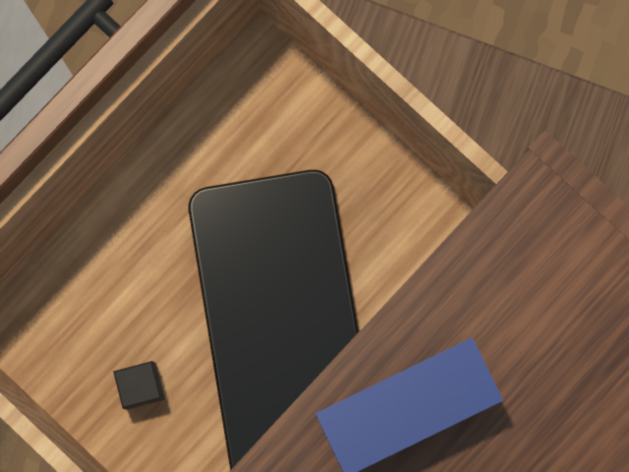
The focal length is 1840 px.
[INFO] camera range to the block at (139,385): 0.92m
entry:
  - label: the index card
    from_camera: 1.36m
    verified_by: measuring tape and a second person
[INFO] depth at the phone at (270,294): 0.94m
